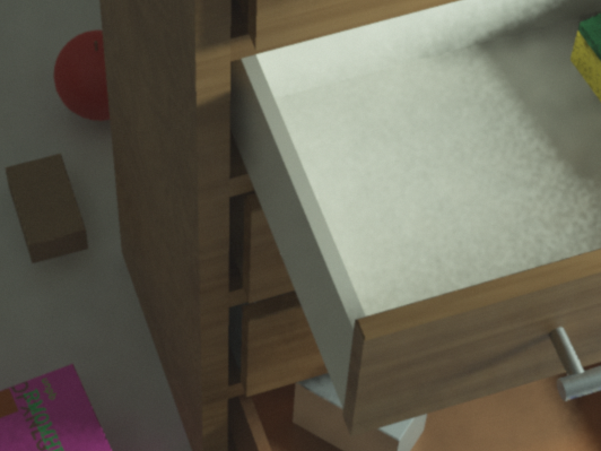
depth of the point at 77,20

156.3 cm

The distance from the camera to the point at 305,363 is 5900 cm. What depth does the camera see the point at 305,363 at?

5900 cm can't be right. It looks like about 121.4 cm.

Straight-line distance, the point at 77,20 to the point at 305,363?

47.2 cm

